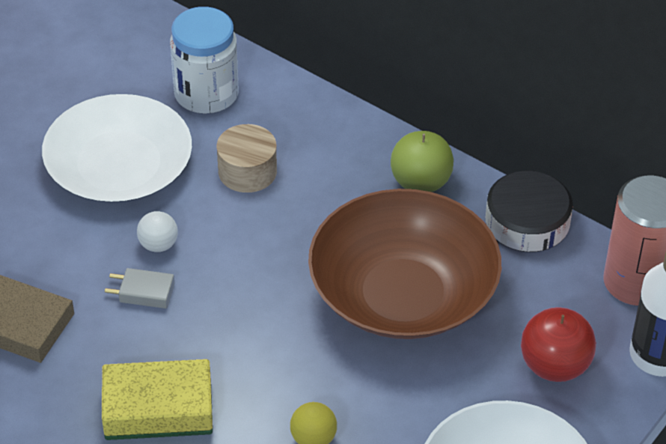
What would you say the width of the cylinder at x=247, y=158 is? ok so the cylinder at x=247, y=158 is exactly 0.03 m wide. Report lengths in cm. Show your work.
Real size = 3.0 cm (from the question)
No estimate is needed, so the answer is 3.0 cm.
